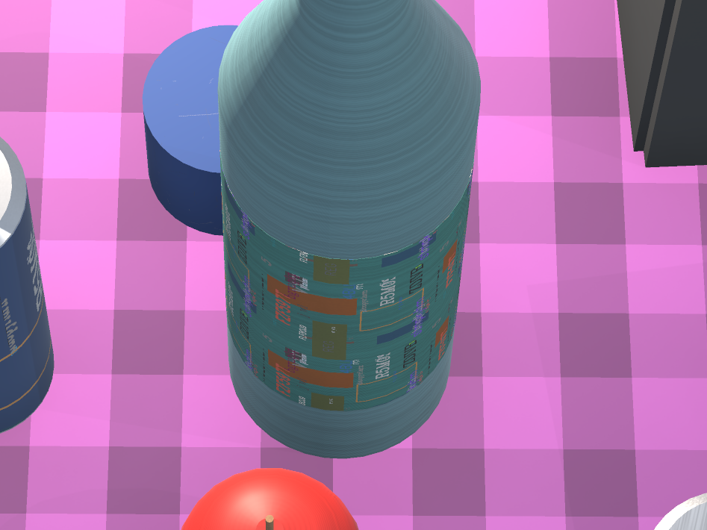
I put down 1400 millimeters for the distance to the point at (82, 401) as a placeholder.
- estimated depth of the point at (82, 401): 1050 millimeters.
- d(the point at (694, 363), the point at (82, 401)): 209 millimeters.
